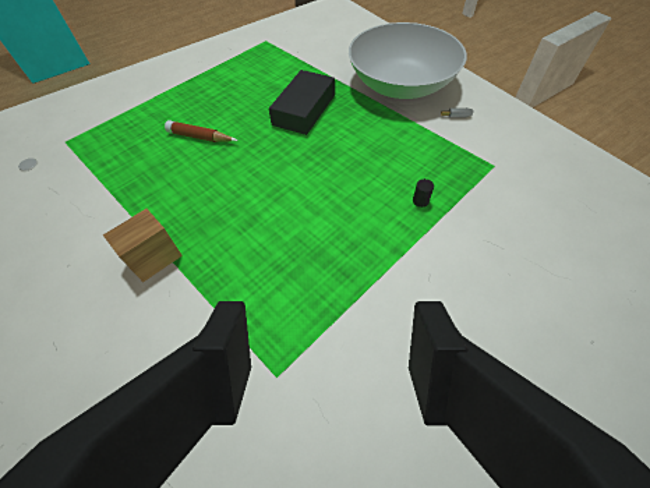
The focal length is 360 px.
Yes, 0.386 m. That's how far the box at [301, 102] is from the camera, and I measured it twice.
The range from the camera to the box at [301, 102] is 0.386 m.
